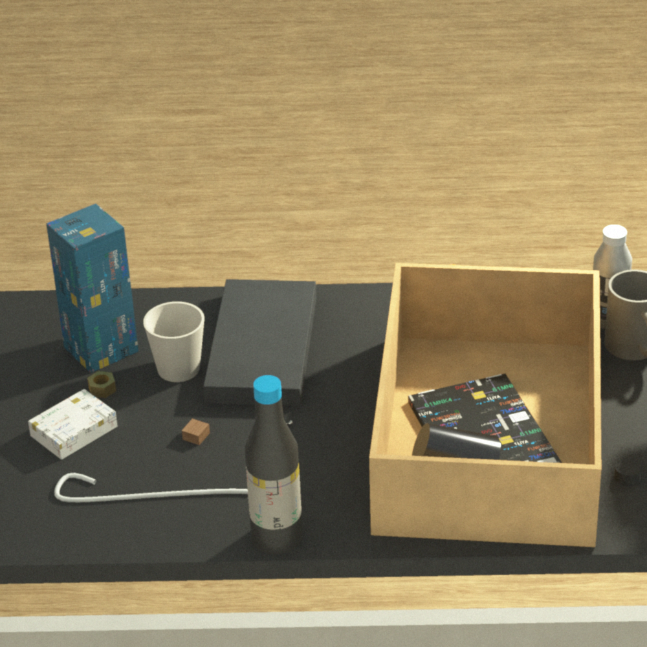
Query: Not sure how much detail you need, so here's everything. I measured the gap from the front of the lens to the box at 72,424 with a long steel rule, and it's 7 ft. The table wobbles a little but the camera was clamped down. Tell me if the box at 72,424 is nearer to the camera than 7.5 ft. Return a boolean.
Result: True
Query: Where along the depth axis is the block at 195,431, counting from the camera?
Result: 7 ft.
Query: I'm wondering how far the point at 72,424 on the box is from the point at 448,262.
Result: 4.7 ft.
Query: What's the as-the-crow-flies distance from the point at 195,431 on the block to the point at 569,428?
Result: 1.4 ft.
